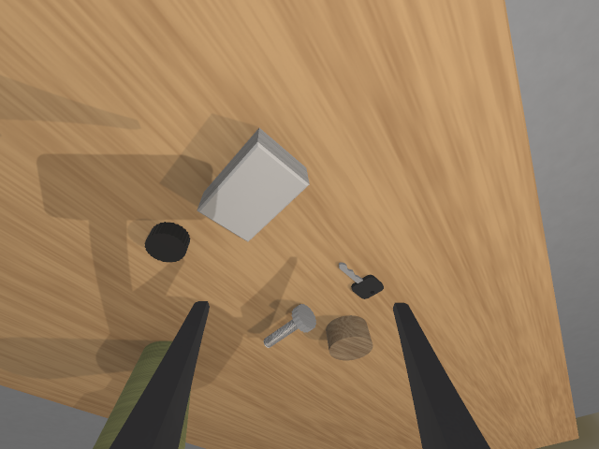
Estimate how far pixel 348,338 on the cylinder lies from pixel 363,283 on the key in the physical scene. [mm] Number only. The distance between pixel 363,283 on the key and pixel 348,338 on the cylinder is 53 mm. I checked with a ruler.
53
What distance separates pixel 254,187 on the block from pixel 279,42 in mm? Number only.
70
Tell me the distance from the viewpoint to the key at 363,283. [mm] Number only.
240
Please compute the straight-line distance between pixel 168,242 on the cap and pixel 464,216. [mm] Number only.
204
